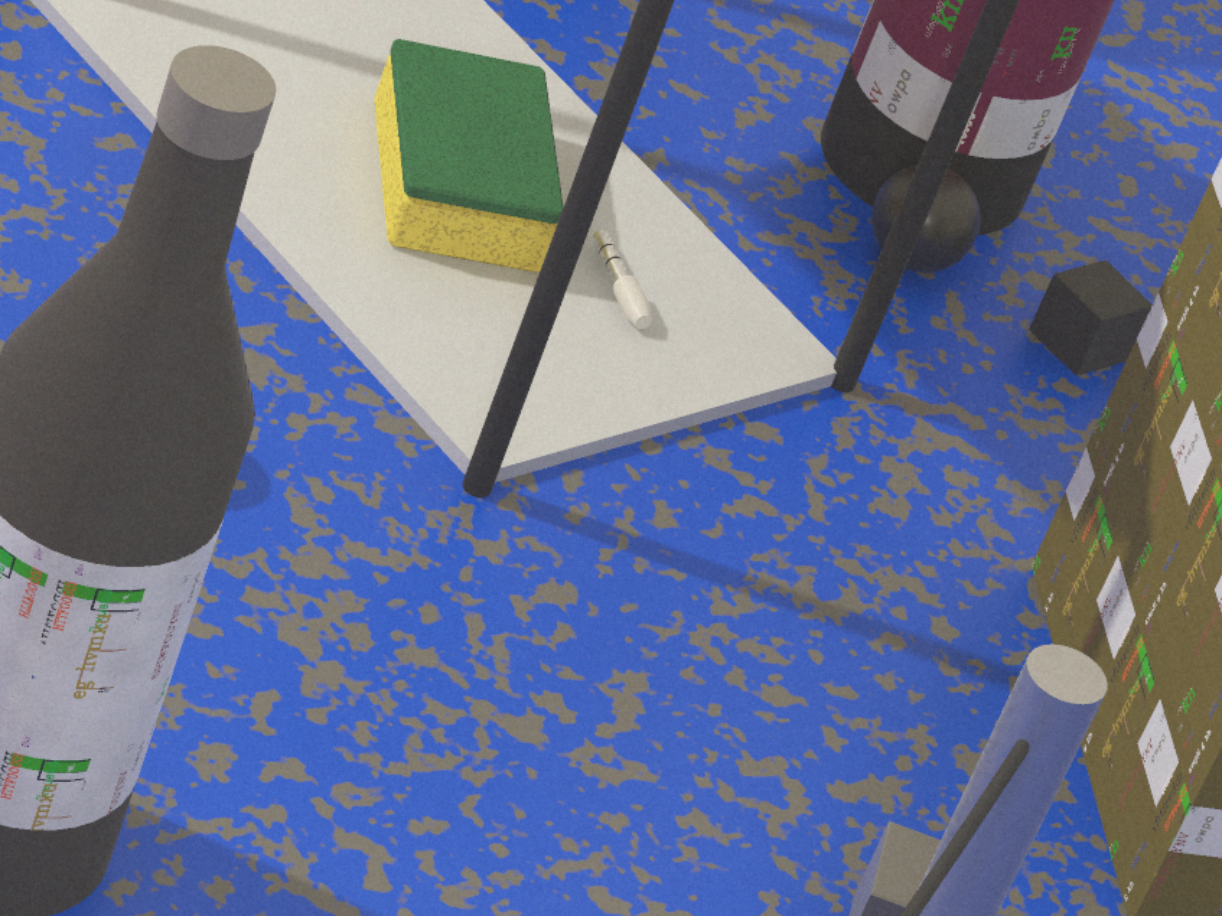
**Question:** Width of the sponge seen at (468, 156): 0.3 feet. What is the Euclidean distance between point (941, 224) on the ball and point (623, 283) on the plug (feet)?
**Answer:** 0.6 feet

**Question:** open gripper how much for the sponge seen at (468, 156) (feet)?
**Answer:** 0.3 feet

